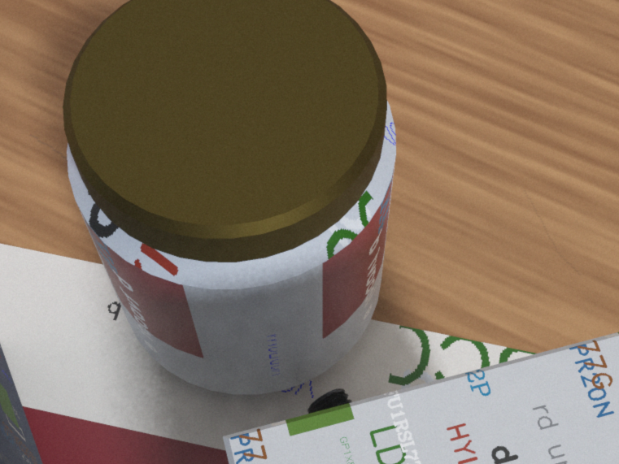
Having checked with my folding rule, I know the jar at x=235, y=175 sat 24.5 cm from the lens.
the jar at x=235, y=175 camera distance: 24.5 cm
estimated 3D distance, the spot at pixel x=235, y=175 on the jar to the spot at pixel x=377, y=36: 17.5 cm
